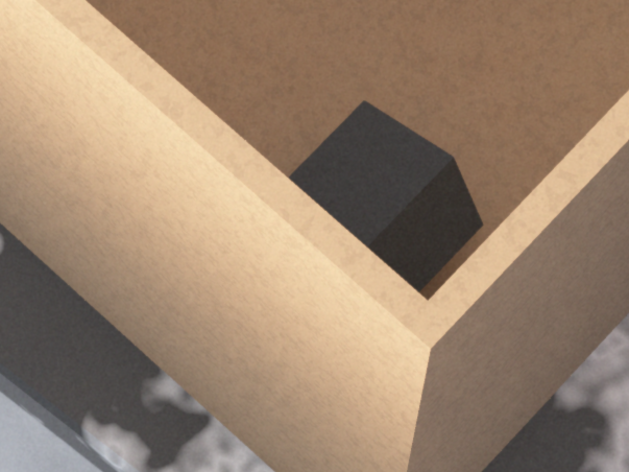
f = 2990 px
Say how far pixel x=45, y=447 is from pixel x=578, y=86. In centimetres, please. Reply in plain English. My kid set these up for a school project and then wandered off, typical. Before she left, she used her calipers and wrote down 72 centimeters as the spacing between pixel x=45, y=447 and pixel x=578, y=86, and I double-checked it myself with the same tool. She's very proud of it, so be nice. It comes to 72 centimeters.
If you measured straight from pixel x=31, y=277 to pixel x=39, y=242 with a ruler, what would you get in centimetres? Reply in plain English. I get 2 centimeters.
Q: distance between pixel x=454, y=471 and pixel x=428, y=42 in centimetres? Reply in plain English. Straight line: 14 centimeters.
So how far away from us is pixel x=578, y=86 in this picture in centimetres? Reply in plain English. That's 85 centimeters.
